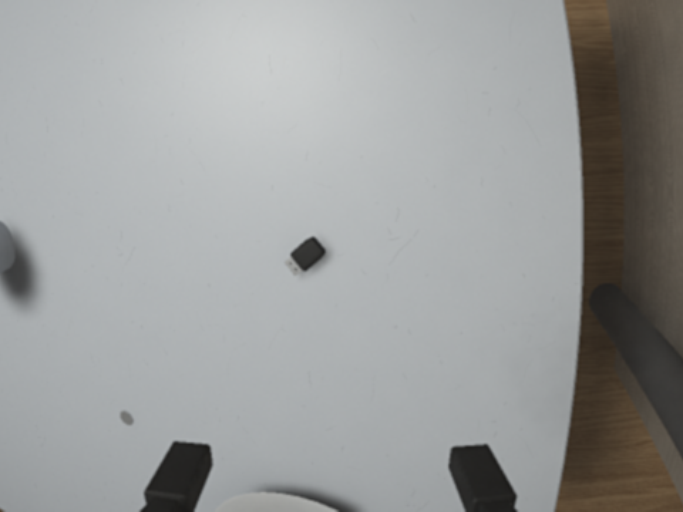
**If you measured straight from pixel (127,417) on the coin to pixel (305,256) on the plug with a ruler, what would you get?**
30.1 centimeters

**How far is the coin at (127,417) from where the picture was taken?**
46.8 centimeters

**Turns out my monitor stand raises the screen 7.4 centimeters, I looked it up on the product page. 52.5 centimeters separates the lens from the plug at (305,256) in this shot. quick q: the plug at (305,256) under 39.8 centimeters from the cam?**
no

